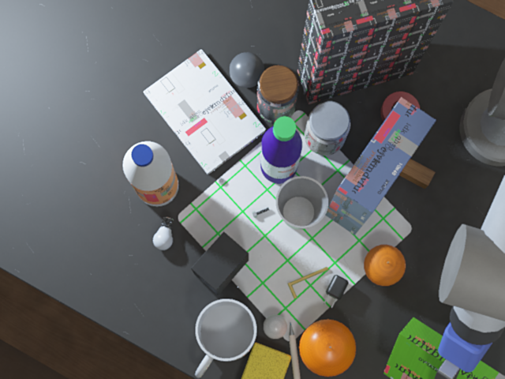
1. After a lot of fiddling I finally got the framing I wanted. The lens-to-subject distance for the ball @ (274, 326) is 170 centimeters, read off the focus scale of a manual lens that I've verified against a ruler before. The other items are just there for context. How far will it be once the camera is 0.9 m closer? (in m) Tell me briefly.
It works out to 0.8 m.
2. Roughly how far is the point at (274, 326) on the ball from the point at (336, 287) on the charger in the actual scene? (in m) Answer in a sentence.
Between the point at (274, 326) on the ball and the point at (336, 287) on the charger, the distance is 0.15 m.
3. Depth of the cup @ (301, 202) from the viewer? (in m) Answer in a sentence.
The cup @ (301, 202) has a depth from the camera of 1.79 m.
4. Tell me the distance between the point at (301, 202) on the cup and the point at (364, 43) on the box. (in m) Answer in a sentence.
Taking depth into account, the point at (301, 202) on the cup and the point at (364, 43) on the box are 0.38 m apart.
